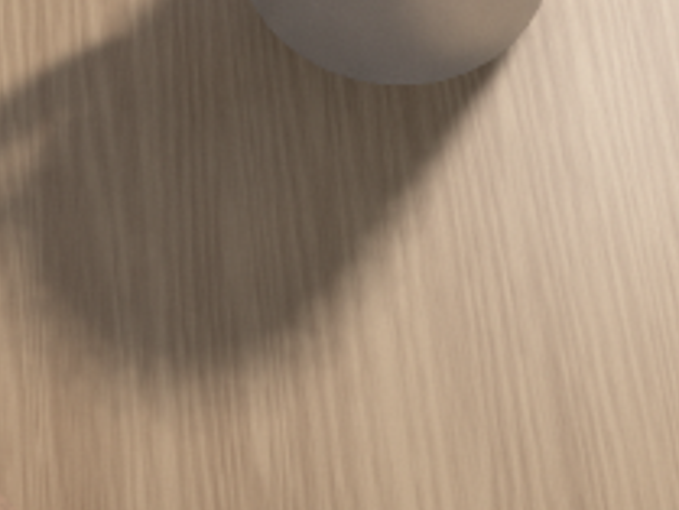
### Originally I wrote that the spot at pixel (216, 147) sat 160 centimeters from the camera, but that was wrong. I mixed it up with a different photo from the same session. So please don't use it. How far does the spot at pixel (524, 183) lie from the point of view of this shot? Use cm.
Close to 28.1 cm.

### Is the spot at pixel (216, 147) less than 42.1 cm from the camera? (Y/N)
Y.

